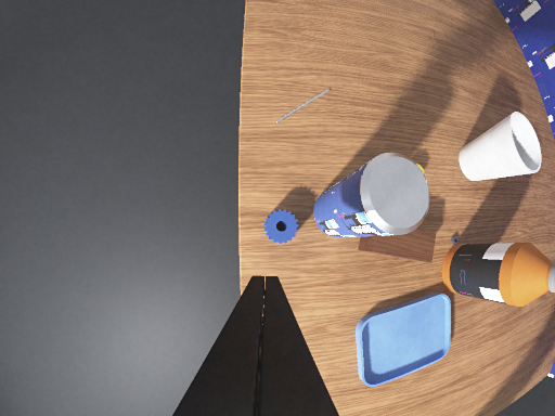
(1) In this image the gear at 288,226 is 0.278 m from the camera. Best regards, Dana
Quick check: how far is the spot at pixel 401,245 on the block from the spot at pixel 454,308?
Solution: about 0.171 m
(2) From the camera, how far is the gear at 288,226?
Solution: 0.278 m
